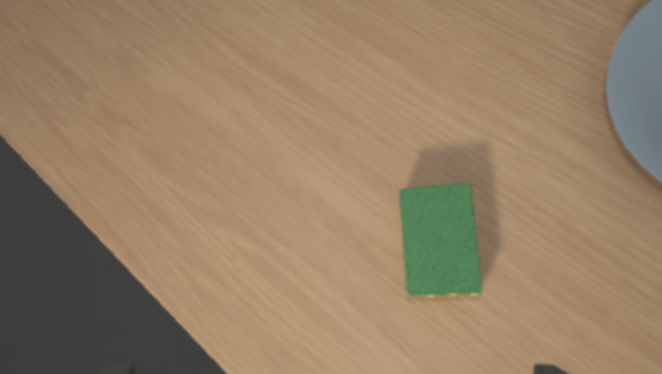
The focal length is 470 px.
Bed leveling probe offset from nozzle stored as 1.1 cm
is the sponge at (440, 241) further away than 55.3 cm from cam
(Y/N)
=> N
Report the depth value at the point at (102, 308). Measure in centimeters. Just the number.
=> 127.9
